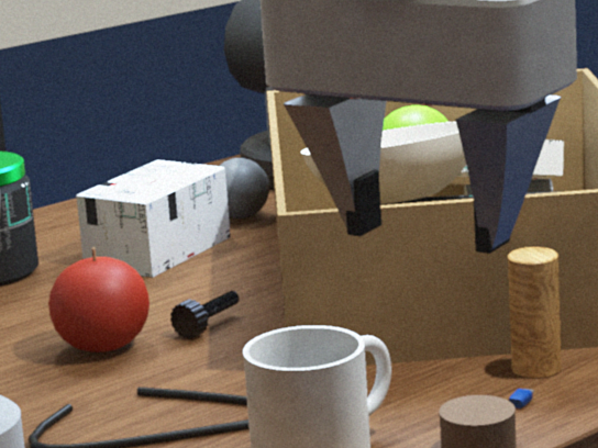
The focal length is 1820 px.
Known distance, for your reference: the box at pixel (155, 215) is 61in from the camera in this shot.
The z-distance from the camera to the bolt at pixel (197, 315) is 55in.
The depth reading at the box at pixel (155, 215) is 61in.
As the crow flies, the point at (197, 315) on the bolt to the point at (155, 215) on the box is 7in.
